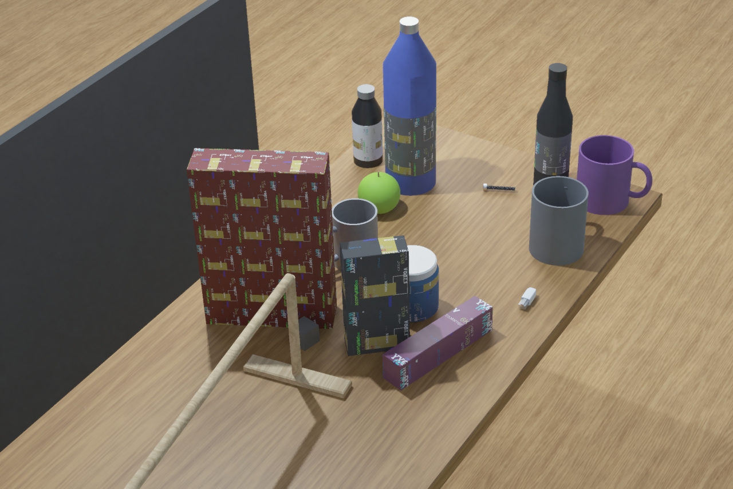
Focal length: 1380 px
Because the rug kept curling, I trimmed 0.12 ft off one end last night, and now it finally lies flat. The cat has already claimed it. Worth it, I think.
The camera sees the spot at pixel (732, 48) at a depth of 14.3 ft.
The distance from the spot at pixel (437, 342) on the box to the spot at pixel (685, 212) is 6.1 ft.
